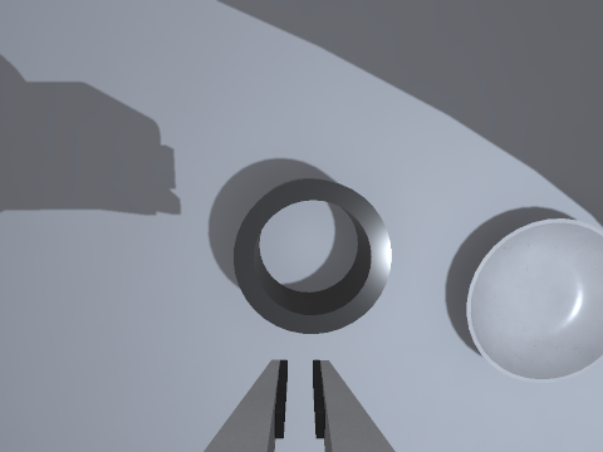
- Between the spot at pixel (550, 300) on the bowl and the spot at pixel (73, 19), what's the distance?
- Approximately 41.3 cm
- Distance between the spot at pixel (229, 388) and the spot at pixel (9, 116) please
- Approximately 26.2 cm
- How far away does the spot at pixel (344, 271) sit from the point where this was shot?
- Approximately 29.4 cm
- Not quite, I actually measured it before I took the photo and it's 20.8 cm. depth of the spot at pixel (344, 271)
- 20.8 cm
